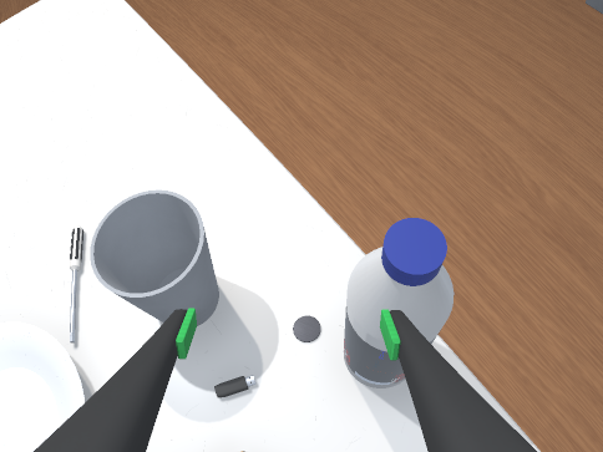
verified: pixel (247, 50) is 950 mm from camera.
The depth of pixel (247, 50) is 950 mm.
